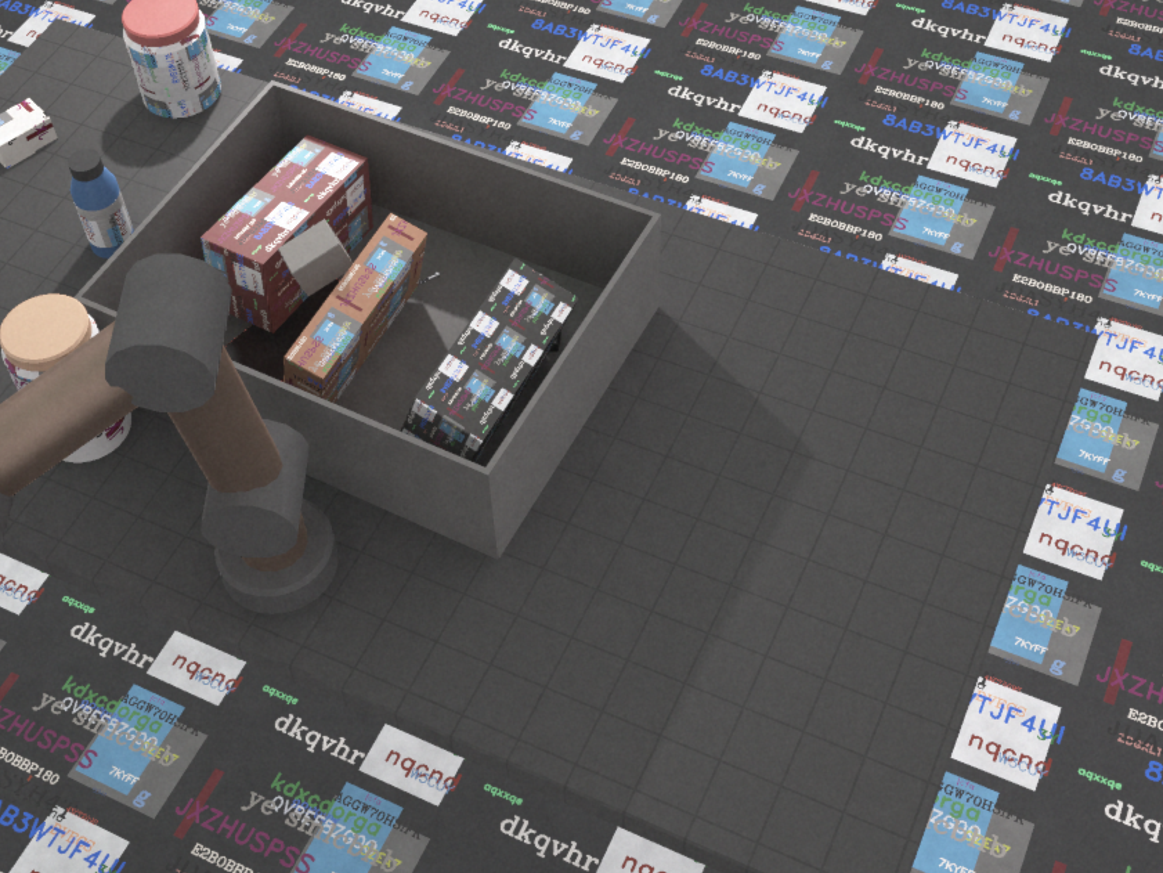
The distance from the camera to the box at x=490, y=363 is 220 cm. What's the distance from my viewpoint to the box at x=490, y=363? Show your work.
Distance = 220.0 cm (your figure)
Answer: 220.0 cm
